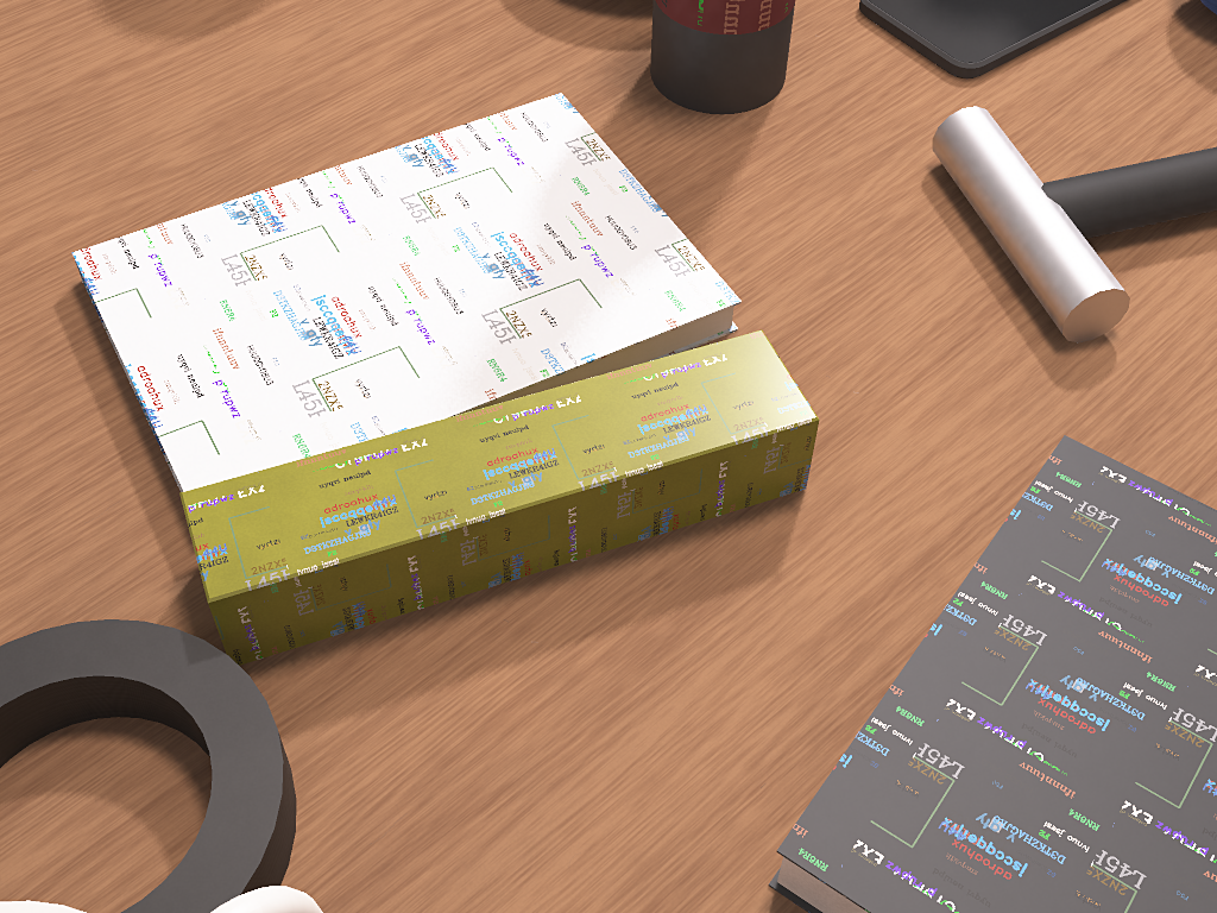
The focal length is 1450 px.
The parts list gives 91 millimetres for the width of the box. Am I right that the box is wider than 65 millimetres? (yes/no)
yes

